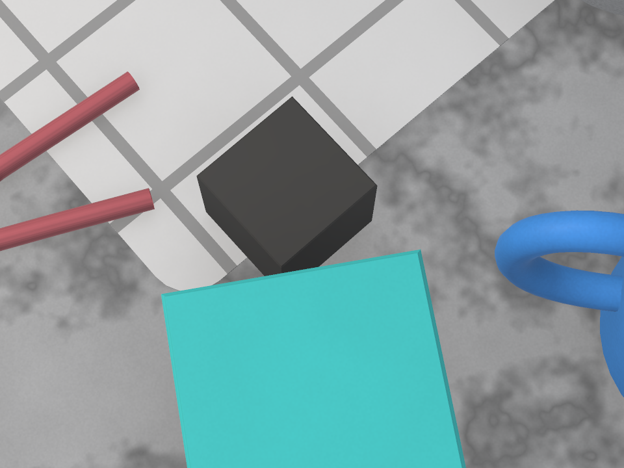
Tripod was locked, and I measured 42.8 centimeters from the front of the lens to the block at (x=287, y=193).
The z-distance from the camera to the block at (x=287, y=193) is 42.8 centimeters.
